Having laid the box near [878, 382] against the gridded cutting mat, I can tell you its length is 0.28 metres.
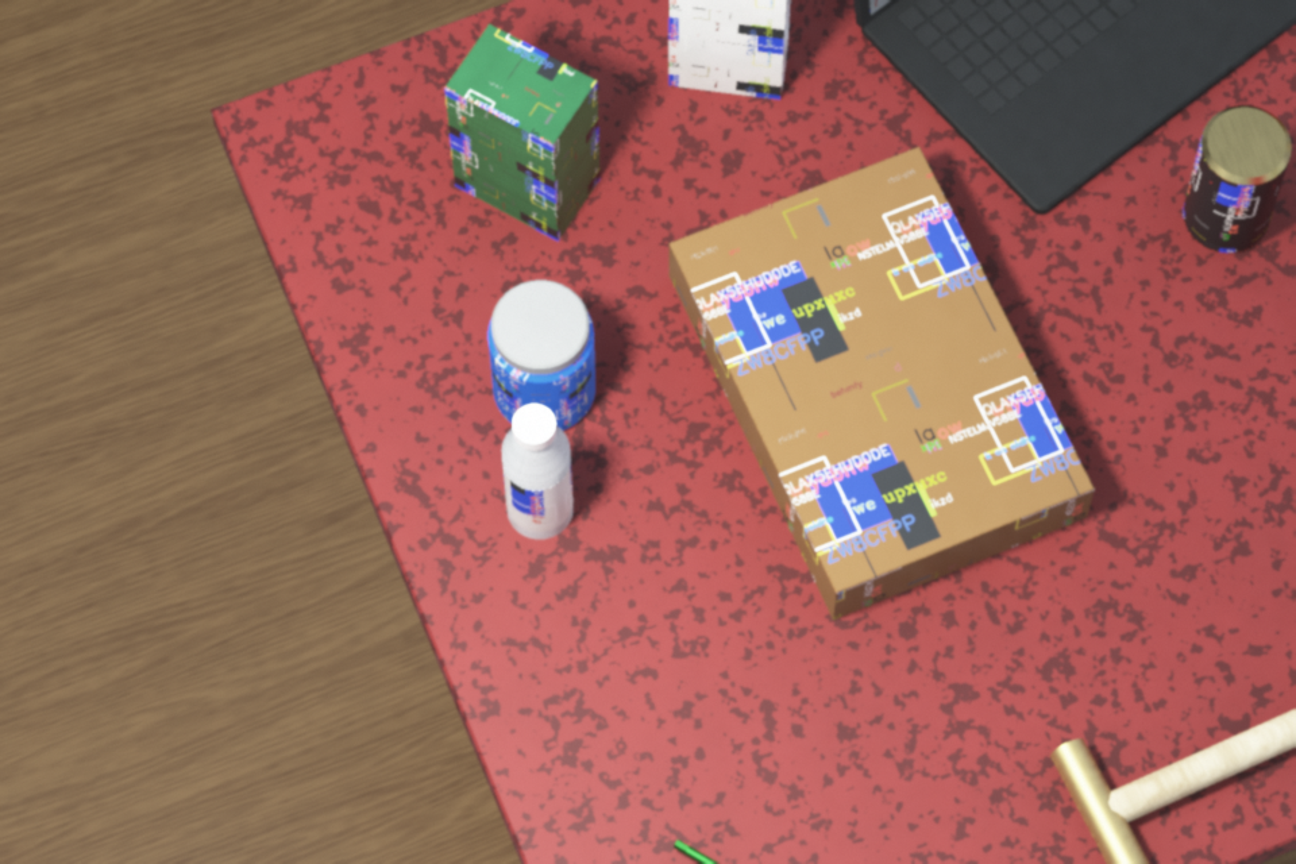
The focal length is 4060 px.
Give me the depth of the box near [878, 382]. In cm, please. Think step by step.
Actual size = 28.0 cm, as given
Edges: (792, 196), (968, 564)
Size in pixels = √((968 − 792)² + (564 − 196)²) = 408 px
Depth = focal length × actual size ÷ size in pixels = 4060 × 28.0 ÷ 408 = 278.6 cm
